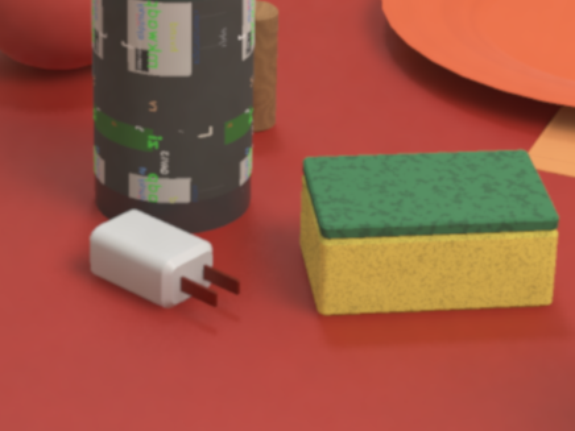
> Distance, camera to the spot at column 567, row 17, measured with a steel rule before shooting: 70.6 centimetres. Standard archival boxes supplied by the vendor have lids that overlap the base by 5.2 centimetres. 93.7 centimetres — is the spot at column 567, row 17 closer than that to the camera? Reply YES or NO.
YES
